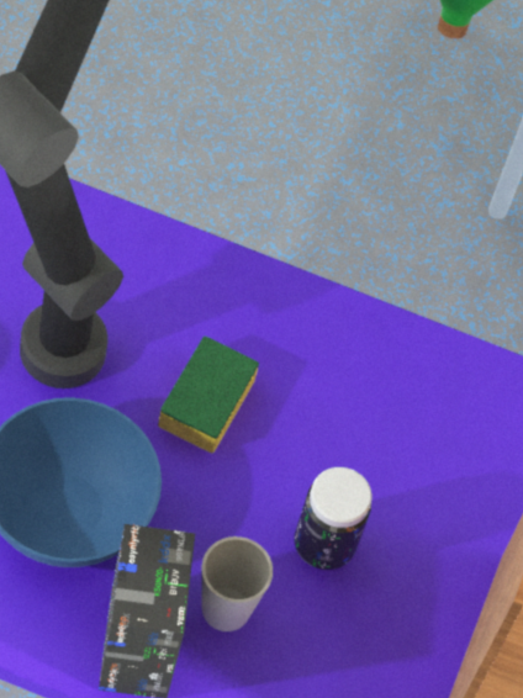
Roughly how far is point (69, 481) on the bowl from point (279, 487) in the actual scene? About 0.2 meters.
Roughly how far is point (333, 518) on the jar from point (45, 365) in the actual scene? About 0.3 meters.
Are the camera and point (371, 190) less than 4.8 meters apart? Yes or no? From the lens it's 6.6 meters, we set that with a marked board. No.
